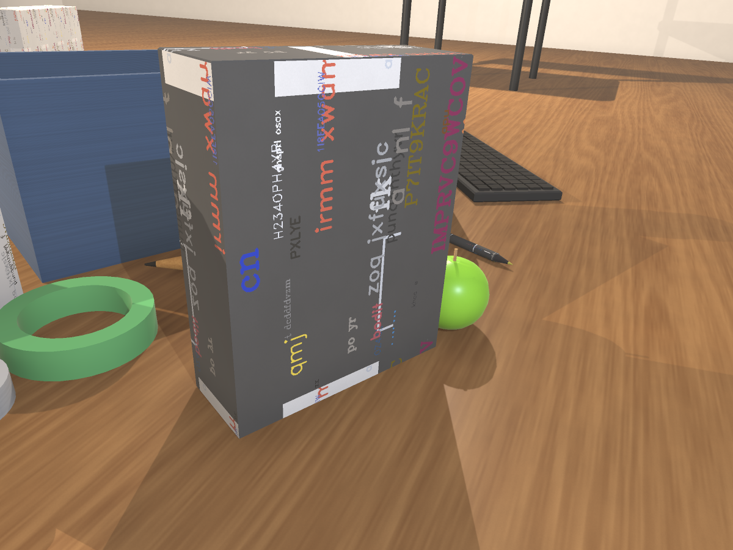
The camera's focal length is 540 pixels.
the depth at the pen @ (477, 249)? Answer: 0.57 meters
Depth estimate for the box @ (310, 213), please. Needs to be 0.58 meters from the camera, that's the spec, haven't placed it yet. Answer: 0.29 meters
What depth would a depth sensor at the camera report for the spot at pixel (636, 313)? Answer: 0.49 meters
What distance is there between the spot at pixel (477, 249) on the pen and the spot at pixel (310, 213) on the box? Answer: 0.32 meters
